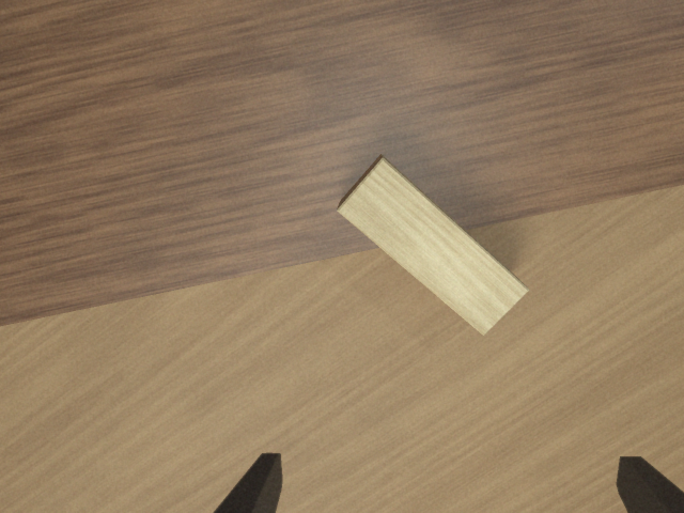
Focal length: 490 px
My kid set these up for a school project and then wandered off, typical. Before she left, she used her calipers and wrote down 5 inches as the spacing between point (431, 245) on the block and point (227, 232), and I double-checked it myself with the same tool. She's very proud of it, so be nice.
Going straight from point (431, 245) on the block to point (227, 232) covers 5 inches.
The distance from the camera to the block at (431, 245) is 10.6 inches.
